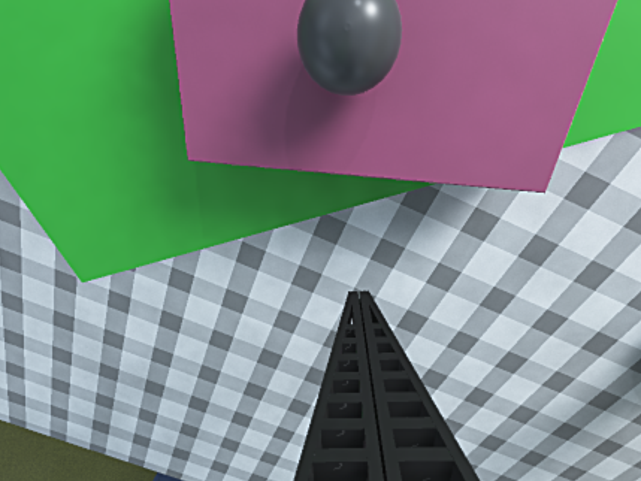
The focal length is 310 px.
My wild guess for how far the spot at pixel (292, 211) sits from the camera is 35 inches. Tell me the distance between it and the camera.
Approximately 9.5 inches.
